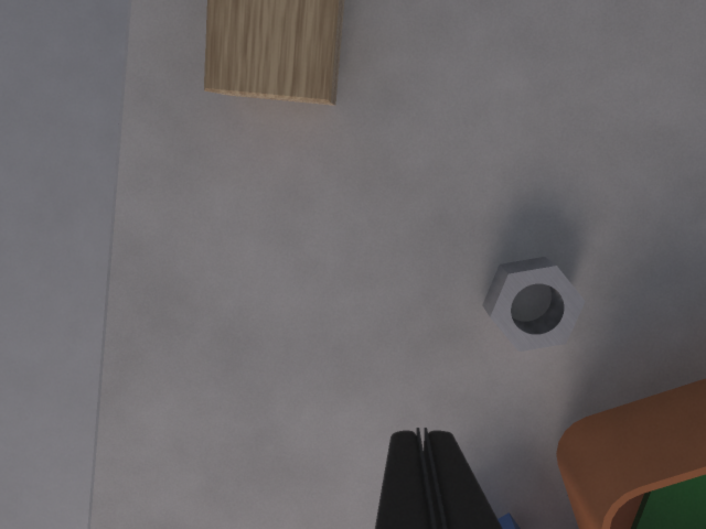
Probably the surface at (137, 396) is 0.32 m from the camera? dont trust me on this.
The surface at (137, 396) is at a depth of 0.28 m.
